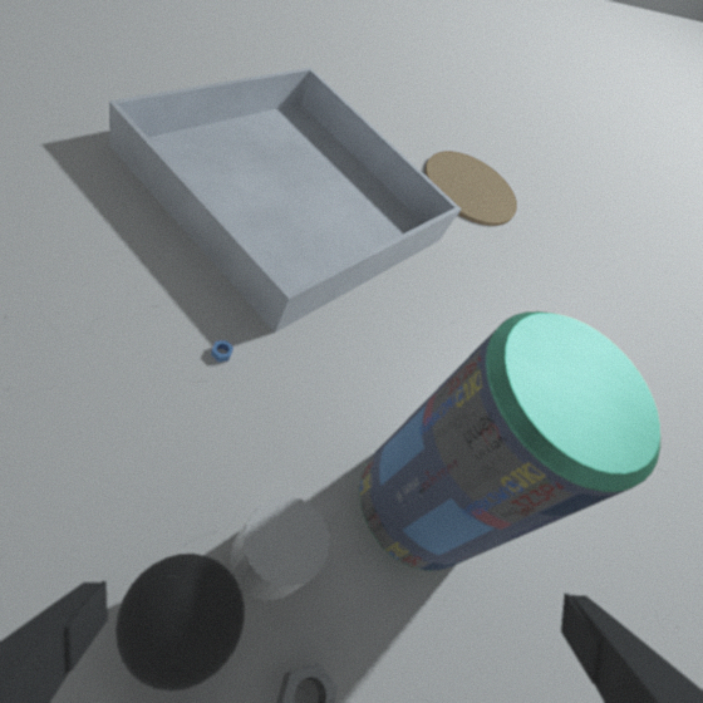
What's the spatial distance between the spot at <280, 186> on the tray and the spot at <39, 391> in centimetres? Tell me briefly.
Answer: About 19.9 centimetres apart.
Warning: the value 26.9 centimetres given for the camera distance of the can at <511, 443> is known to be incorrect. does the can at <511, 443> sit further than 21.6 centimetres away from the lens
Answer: no
